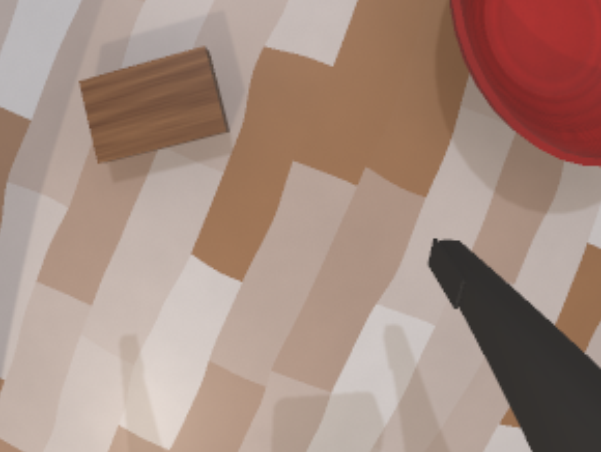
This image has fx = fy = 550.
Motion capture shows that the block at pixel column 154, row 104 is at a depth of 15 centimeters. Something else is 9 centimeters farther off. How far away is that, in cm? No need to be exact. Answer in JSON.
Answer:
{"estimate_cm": 24}
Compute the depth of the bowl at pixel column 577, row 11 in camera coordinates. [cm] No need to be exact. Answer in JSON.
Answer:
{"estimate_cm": 16}
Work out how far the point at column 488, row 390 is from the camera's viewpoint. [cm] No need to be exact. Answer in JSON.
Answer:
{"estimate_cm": 18}
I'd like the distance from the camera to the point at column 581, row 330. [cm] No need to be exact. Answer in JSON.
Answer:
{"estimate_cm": 18}
